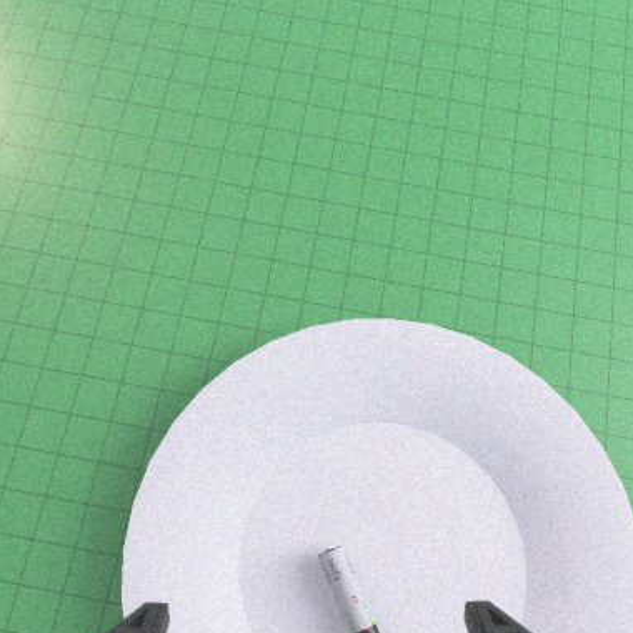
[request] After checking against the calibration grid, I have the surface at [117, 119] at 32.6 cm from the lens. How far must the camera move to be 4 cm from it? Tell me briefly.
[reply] Going by the figure you gave, it's 28.6 cm.
